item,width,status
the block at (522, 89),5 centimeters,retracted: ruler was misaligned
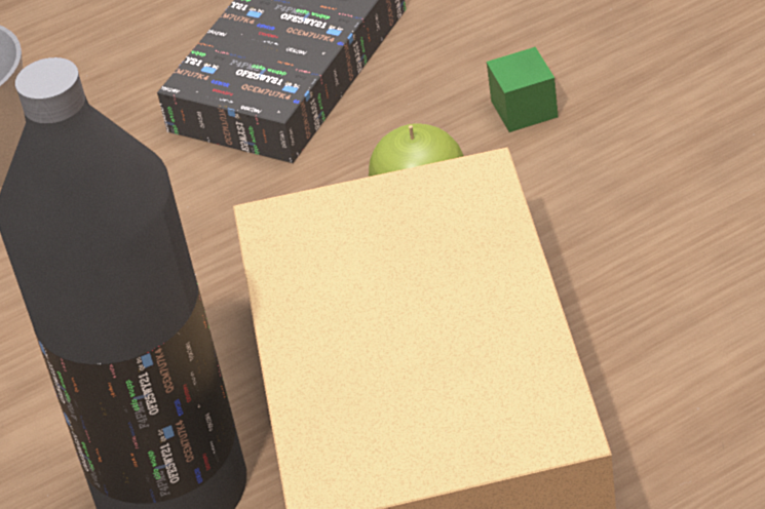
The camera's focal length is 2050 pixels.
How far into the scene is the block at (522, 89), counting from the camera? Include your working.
Physical size ≈ 4.5 cm
Edge pixels: (491, 98), (553, 80)
Size in pixels = sqrt((553 - 491)^2 + (98 - 80)^2) = 65 px
Depth = focal length * physical size / size in pixels = 2050 * 4.5 / 65 = 141.9 cm
